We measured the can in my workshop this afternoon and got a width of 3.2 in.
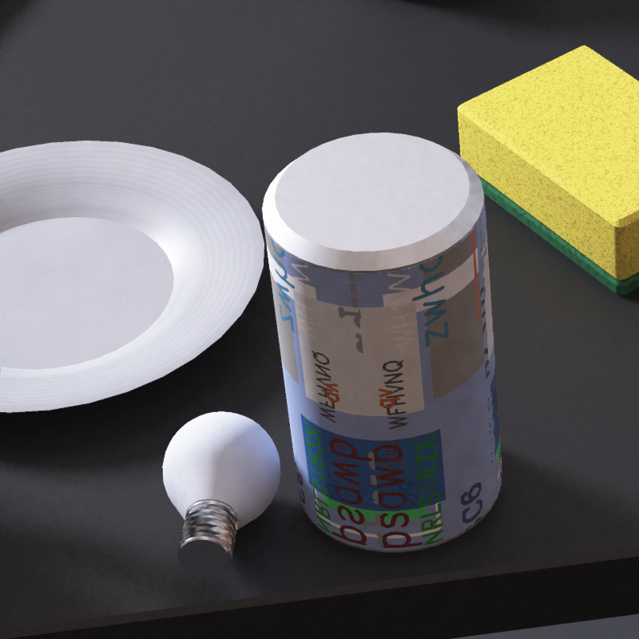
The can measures 3.2 in across.
